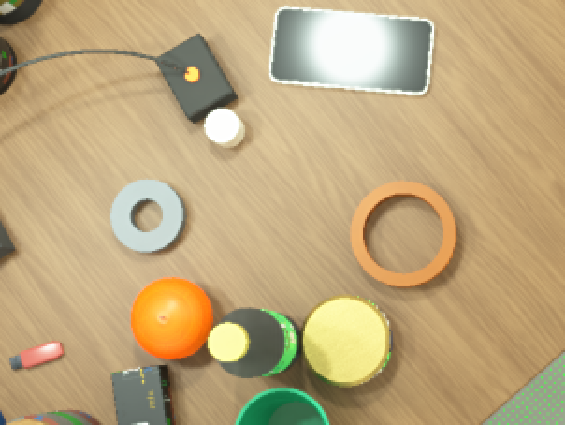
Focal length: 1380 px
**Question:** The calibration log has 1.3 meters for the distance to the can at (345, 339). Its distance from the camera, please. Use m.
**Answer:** 1.3

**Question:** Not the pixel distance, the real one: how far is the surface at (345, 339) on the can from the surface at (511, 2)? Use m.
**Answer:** 0.37

